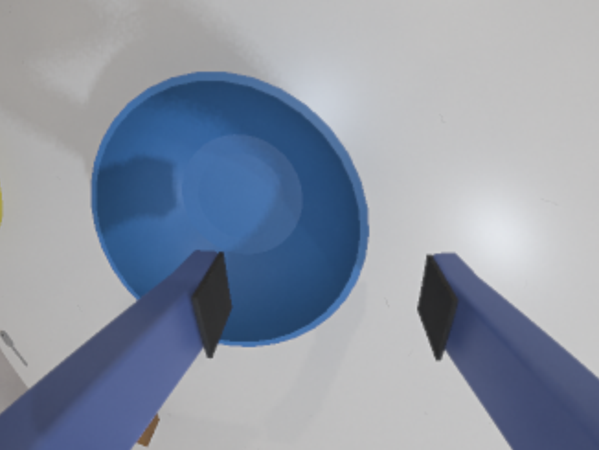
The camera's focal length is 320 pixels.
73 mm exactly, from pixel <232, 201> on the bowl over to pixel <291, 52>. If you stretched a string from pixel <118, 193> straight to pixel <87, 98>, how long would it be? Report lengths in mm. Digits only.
67

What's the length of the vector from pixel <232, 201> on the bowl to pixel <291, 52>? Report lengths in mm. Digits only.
73

